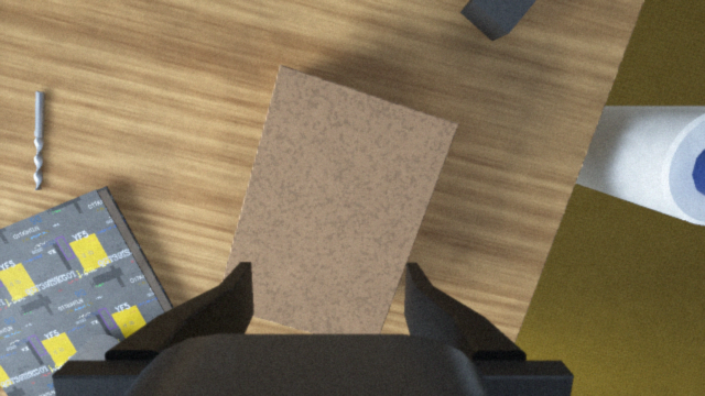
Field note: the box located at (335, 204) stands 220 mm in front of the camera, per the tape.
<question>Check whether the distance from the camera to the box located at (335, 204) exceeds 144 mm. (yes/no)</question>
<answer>Yes.</answer>
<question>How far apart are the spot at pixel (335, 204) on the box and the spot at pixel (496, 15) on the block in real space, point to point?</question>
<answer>143 mm.</answer>
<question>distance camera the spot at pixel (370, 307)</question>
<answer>234 mm.</answer>
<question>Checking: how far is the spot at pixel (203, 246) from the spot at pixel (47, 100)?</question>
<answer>141 mm.</answer>
